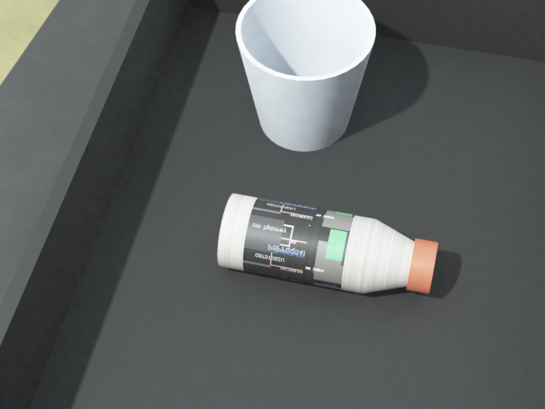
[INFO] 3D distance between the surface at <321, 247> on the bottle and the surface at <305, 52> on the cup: 6.4 in
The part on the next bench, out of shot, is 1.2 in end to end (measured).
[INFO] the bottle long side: 4.8 in
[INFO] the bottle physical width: 1.7 in
